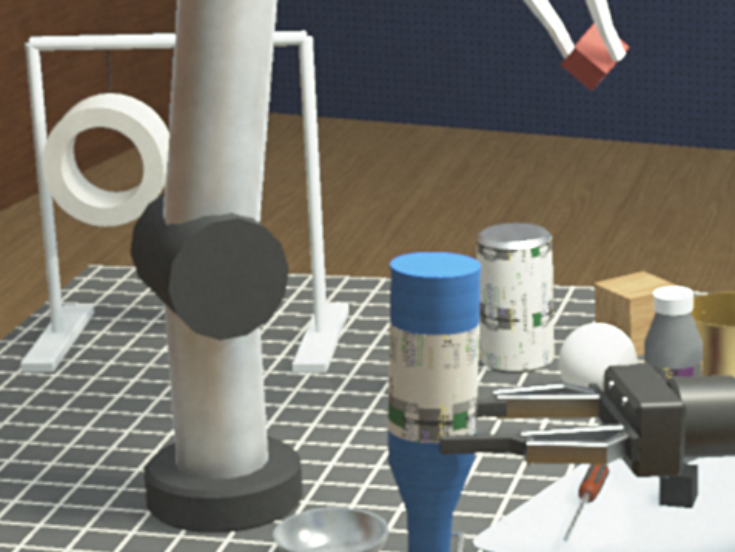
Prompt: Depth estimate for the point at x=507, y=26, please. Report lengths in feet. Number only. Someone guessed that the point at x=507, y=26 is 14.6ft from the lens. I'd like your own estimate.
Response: 18

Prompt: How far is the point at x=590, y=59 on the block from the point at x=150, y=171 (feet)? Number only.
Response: 1.5

